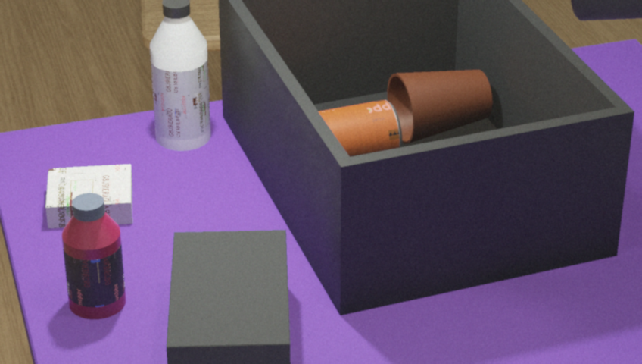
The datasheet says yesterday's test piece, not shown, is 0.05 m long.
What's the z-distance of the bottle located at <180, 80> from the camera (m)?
1.76 metres
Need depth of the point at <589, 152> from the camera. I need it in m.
1.56 metres
